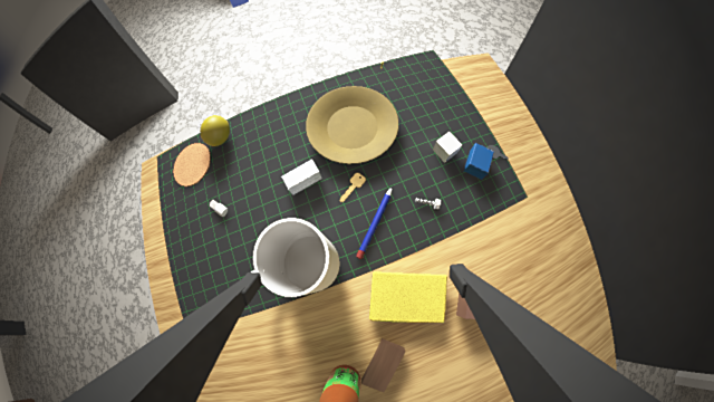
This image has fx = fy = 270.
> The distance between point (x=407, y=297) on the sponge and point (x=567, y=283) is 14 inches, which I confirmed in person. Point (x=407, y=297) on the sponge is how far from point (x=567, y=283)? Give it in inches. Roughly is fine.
14
